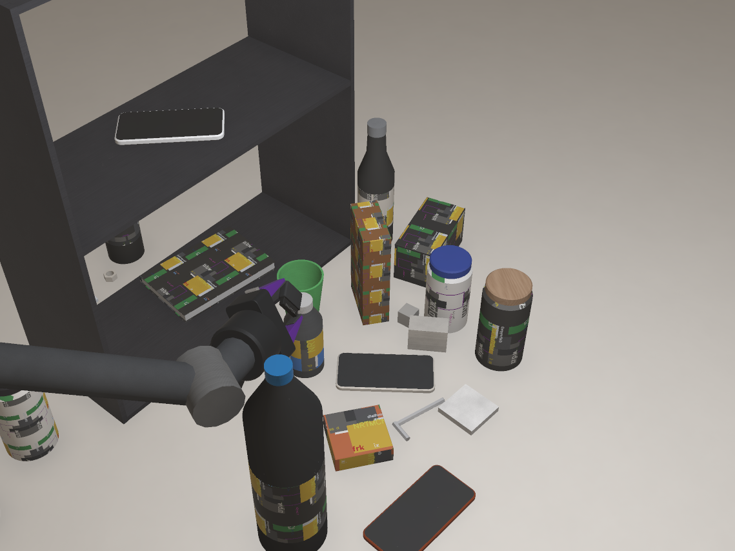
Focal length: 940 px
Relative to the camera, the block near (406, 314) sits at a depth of 1430 millimetres.
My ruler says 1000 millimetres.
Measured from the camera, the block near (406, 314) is 1000 millimetres away.
